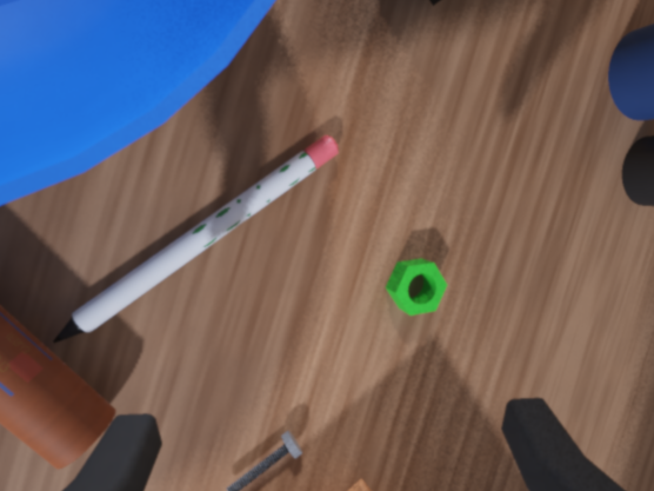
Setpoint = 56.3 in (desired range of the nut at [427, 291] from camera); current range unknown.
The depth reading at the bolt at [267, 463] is 6.5 in.
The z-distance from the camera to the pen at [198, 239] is 5.7 in.
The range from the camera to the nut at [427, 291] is 6.9 in.
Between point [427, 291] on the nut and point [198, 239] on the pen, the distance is 3.5 in.
